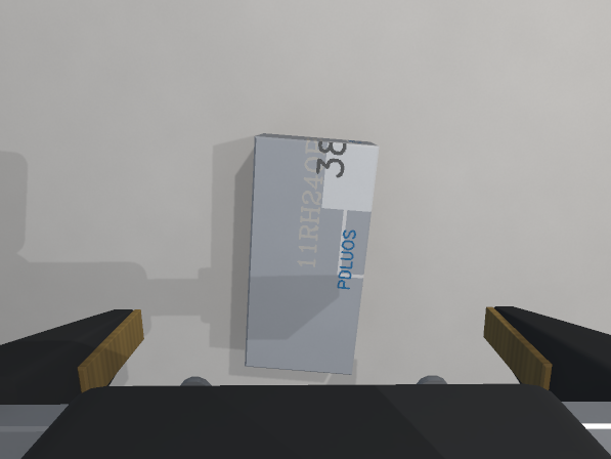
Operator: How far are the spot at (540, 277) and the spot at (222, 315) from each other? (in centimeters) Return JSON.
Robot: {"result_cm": 15.2}
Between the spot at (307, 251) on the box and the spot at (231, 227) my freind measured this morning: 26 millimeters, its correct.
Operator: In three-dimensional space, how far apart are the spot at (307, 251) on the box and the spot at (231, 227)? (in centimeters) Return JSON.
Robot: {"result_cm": 2.6}
